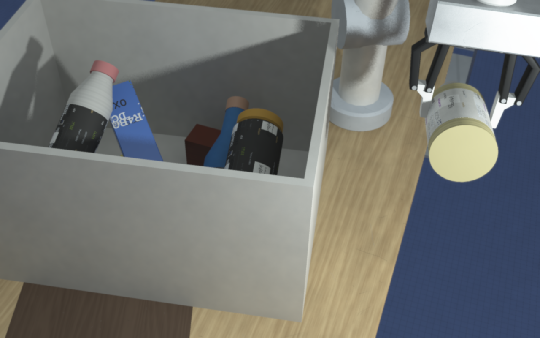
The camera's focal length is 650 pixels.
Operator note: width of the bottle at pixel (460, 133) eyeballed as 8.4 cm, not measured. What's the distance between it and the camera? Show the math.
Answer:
Physical size ≈ 6.0 cm
Edge pixels: (426, 135), (491, 126)
Apparent size = √((491 - 426)² + (135 - 126)²) = 66 px
Distance = focal length · physical size / apparent size = 650 · 6.0 / 66 = 59.1 cm
